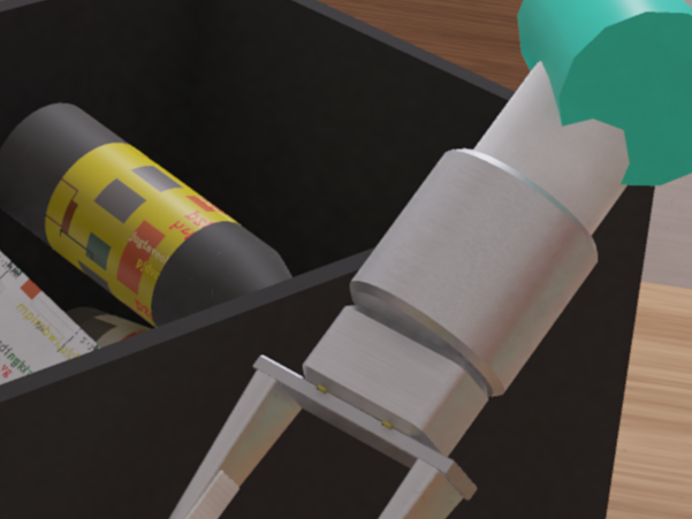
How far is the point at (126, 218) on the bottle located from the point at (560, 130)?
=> ~32cm
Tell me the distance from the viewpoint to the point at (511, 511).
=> ~147cm
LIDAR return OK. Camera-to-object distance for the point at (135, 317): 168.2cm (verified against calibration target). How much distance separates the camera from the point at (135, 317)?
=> 168.2cm
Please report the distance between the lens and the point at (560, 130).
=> ~119.9cm
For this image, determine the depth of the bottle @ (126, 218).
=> ~146.3cm
